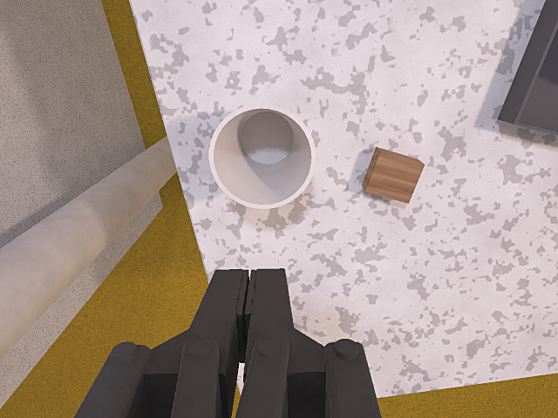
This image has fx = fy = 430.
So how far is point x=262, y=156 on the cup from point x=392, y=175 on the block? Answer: approximately 0.105 m
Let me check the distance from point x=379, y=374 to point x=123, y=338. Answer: approximately 1.233 m
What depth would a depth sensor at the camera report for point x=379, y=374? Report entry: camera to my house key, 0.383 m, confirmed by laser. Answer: approximately 0.427 m
